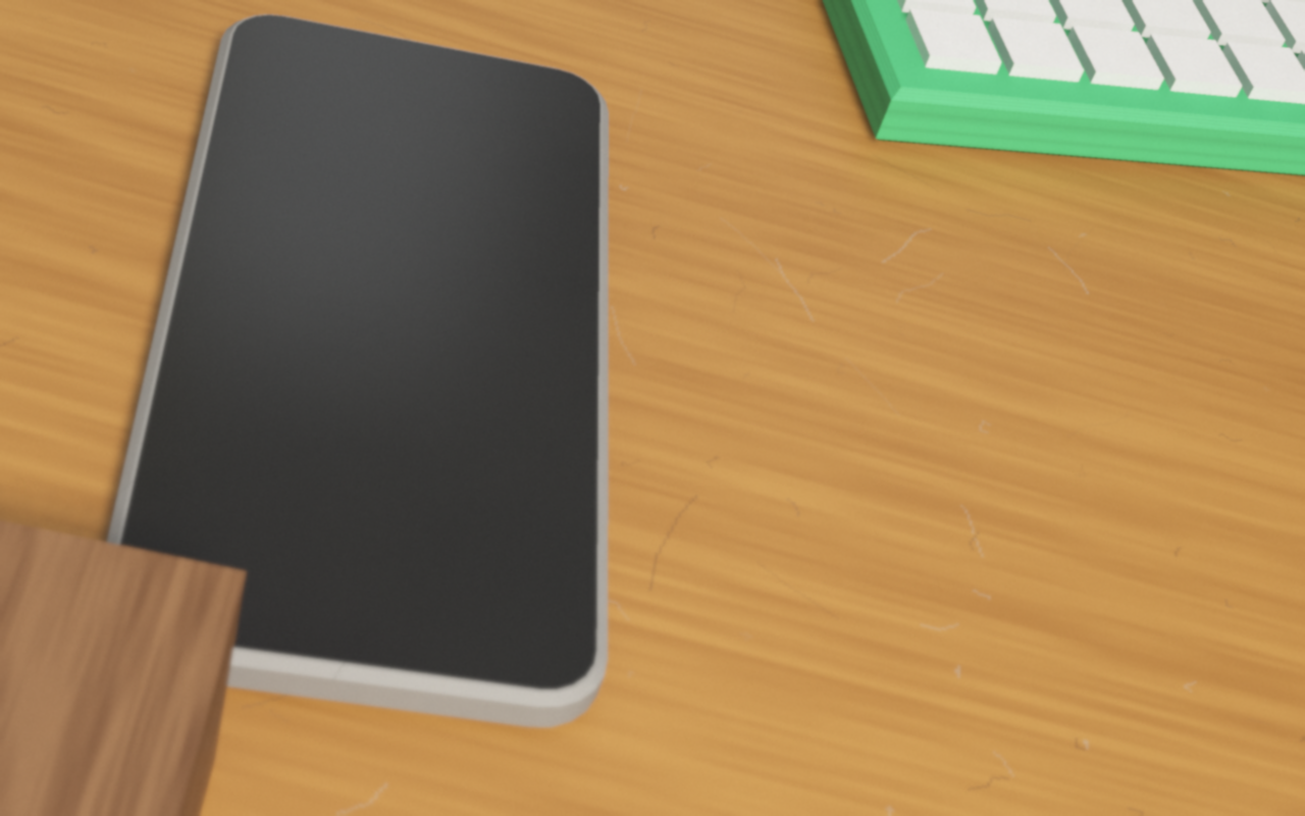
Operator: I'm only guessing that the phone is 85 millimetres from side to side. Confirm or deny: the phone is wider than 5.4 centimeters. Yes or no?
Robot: yes
